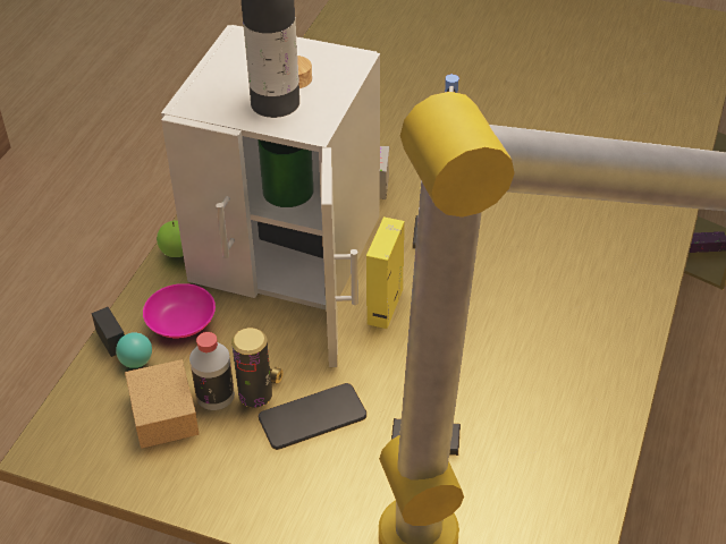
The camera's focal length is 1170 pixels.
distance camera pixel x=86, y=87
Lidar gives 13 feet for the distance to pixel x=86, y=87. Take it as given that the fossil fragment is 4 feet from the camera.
You said it's 13 feet.
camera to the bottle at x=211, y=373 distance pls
6 feet.
